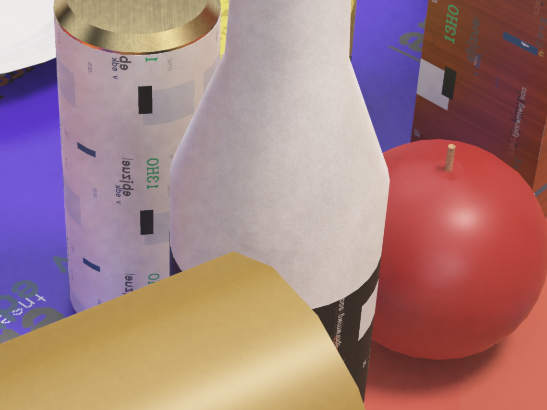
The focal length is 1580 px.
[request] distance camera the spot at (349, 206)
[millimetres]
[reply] Measured from the camera, the spot at (349, 206) is 411 mm away.
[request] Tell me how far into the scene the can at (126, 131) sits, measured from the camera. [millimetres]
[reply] Measured from the camera, the can at (126, 131) is 503 mm away.
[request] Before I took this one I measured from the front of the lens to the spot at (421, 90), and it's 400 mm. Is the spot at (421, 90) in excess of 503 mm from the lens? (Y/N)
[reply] N
